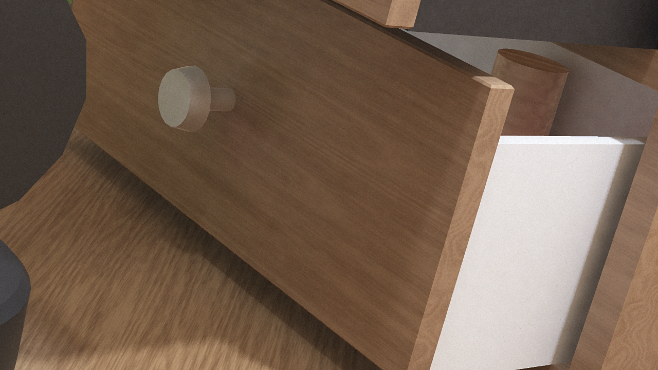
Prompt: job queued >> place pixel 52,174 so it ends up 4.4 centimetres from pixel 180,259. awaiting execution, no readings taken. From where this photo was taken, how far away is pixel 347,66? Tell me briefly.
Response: Depth: 53.9 centimetres.

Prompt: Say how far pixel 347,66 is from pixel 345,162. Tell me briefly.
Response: Approximately 3.7 centimetres.

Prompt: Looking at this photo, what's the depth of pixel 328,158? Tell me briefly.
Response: 54.8 centimetres.

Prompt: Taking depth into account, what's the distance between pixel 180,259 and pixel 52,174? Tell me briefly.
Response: Estimated: 9.7 centimetres.

